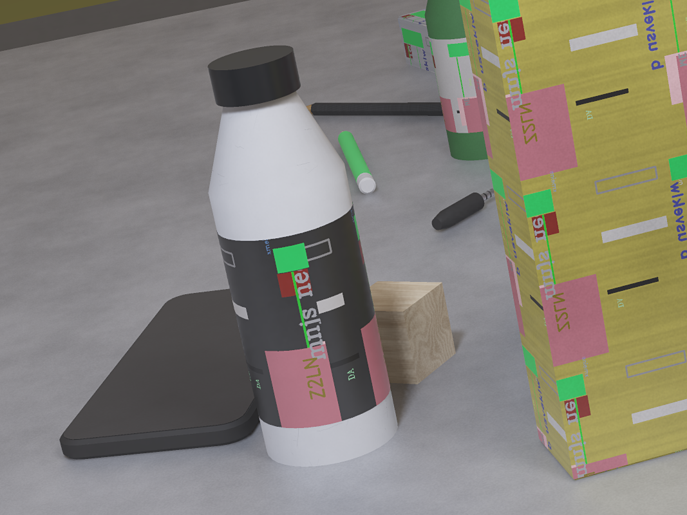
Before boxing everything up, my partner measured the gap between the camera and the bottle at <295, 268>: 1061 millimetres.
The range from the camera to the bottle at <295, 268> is 1061 millimetres.
